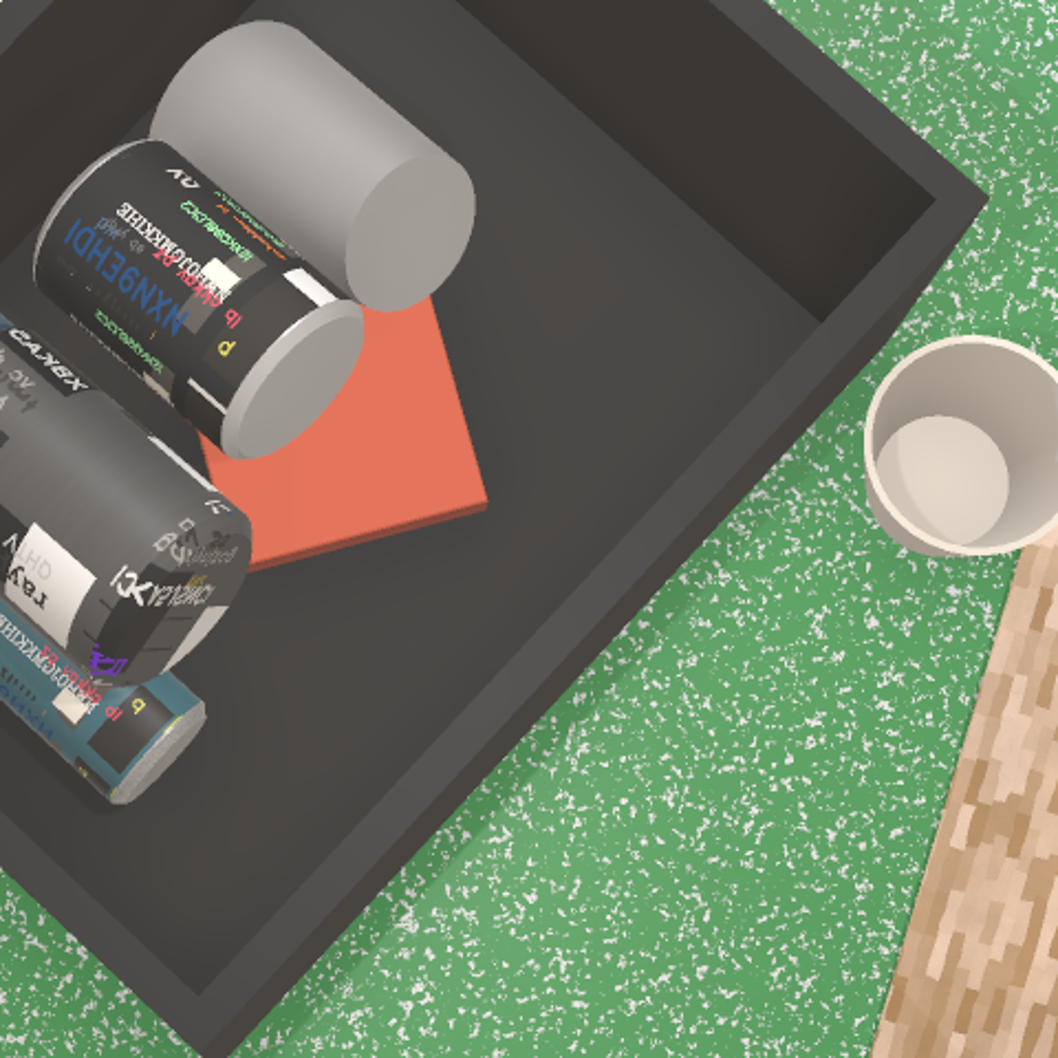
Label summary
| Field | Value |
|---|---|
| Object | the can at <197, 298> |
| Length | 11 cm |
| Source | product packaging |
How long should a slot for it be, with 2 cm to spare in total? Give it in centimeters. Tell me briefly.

That would be 13 cm.

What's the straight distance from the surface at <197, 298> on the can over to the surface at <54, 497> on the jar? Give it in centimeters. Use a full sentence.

Measured in 3D, the distance from the surface at <197, 298> on the can to the surface at <54, 497> on the jar is 8 cm.

